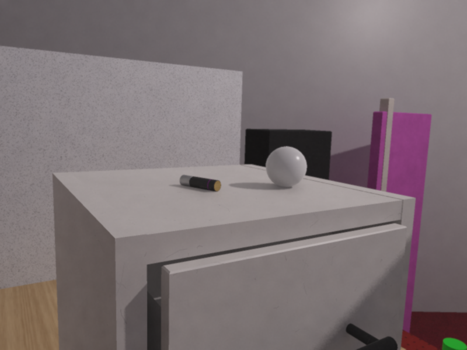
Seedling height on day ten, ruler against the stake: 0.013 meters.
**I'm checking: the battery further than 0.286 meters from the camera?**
yes

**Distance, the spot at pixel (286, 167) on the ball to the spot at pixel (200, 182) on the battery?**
0.081 meters

